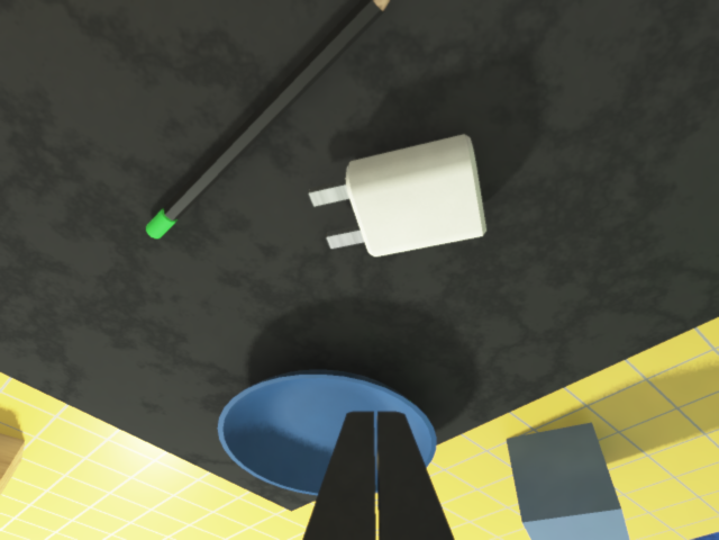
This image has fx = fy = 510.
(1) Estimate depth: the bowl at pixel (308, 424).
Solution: About 0.318 meters from the camera.
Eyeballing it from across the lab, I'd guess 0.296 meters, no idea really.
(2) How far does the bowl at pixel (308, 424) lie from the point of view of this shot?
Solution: About 0.318 meters.
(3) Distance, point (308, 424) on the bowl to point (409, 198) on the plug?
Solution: I get 0.185 meters.
